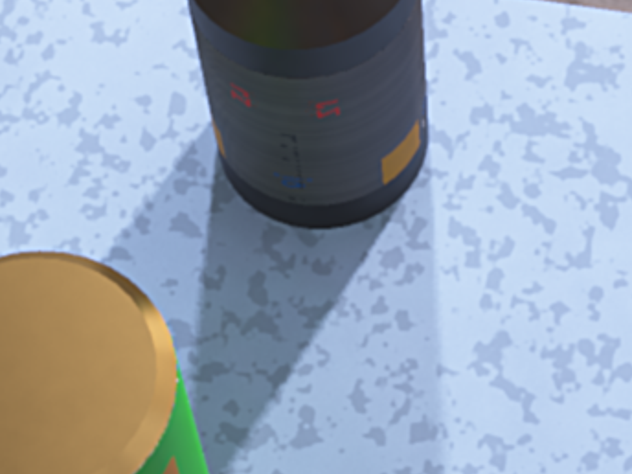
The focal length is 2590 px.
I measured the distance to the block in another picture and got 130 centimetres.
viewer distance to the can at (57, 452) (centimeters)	56.9
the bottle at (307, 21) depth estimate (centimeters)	63.8
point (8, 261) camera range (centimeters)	59.2
